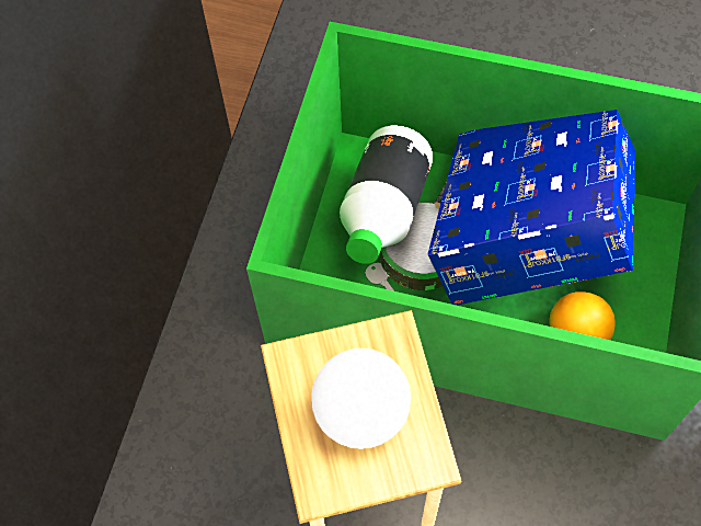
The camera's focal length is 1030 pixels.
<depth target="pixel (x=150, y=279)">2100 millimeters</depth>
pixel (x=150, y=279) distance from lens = 2100 millimeters
